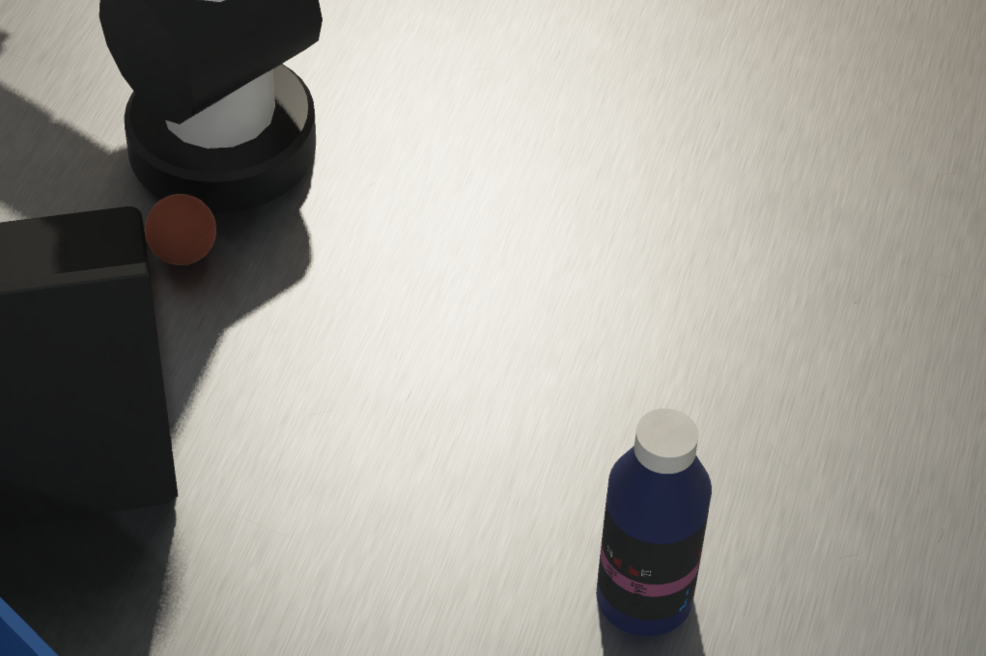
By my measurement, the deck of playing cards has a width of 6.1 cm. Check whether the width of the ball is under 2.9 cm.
No
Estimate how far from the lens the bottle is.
I'd estimate 107.5 cm.
